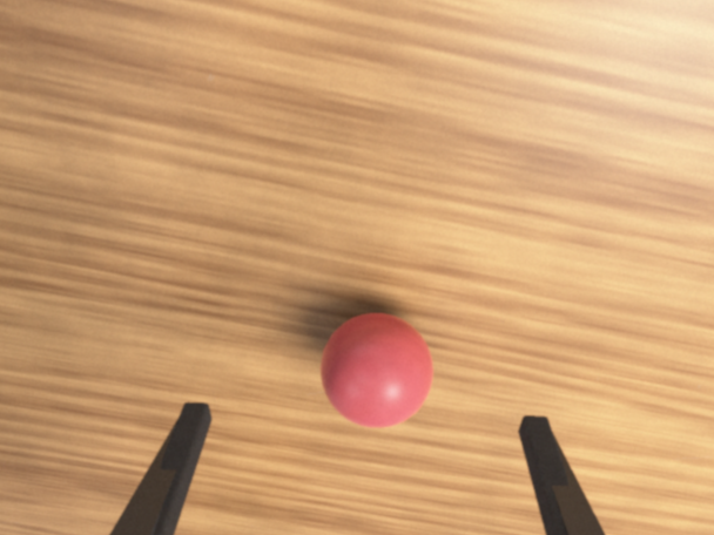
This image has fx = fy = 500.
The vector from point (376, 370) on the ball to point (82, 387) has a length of 14.9 cm.
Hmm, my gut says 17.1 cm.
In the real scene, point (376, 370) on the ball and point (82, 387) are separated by 14.9 cm, point to point.
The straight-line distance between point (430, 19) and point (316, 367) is 13.7 cm.
